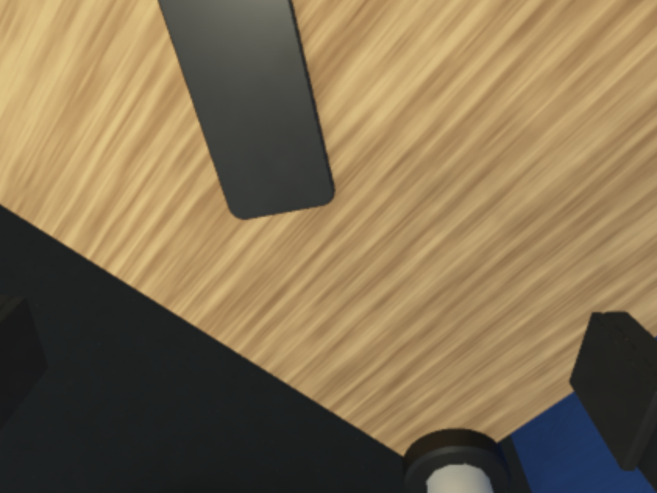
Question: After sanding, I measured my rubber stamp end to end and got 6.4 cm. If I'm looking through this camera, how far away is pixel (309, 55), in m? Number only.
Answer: 0.254

